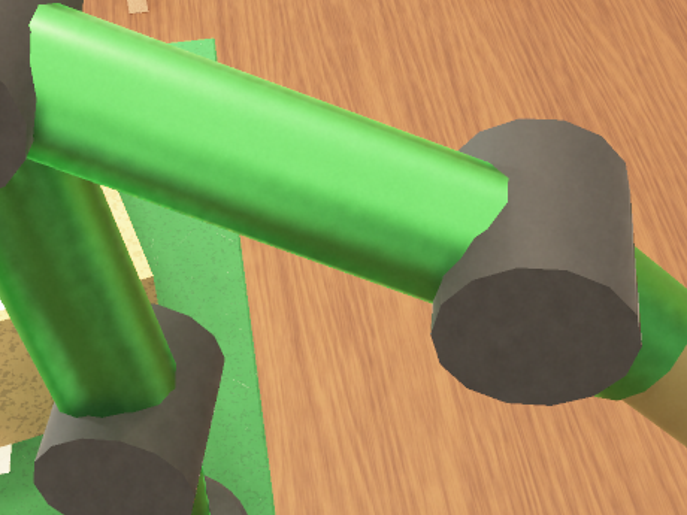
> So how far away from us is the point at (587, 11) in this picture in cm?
around 282.8 cm
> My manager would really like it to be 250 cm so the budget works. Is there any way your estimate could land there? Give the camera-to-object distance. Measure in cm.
around 282.8 cm
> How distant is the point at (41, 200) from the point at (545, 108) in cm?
around 210.3 cm
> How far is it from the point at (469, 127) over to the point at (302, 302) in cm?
around 55.3 cm
